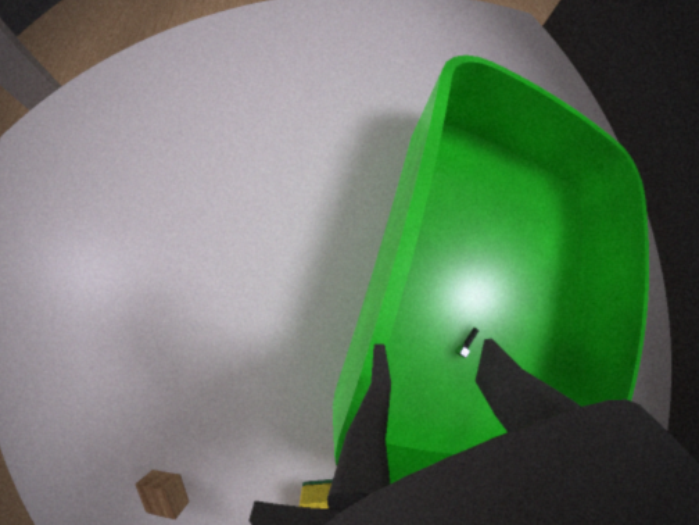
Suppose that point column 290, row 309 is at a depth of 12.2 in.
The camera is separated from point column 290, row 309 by 12.2 in.
